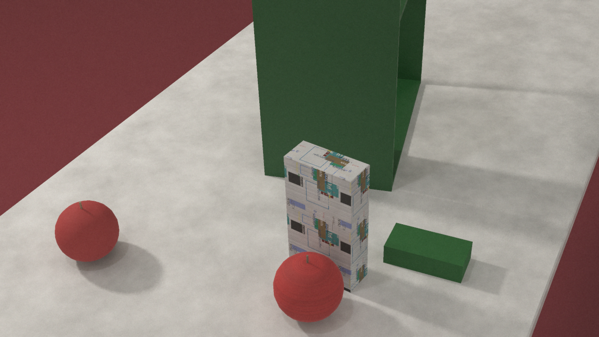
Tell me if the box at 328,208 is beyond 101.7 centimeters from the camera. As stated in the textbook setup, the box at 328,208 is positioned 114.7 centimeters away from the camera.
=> Yes
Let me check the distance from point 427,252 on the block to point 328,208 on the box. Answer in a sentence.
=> Between point 427,252 on the block and point 328,208 on the box, the distance is 20 centimeters.
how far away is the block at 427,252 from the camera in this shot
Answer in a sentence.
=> The camera is separated from the block at 427,252 by 123.5 centimeters.
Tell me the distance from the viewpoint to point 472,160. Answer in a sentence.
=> In camera coordinates, point 472,160 has a depth of 150 centimeters.
